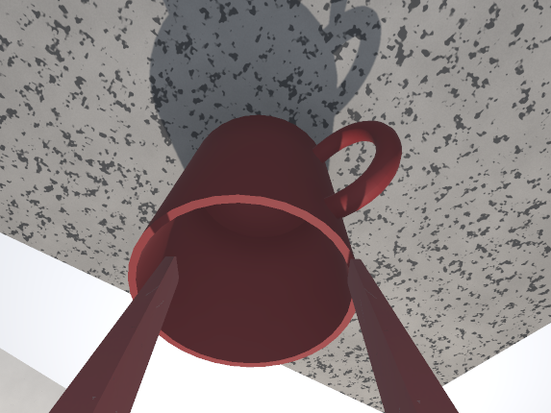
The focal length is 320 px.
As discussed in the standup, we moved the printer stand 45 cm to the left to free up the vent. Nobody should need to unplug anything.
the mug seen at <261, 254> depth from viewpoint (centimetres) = 21
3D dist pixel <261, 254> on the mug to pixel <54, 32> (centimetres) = 17
